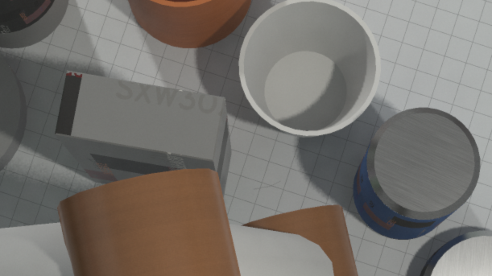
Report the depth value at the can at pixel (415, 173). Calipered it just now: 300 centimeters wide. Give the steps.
300 centimeters can't be right, so I'll go by the picture.
Physical size ≈ 6.4 cm
Edges: (378, 129), (449, 215)
Size in pixels = √((449 − 378)² + (215 − 129)²) = 112 px
Focal length ≈ 1320 px
Distance from the camera = focal length × physical size / size in pixels = 1320 × 6.4 / 112 = 75.4 cm
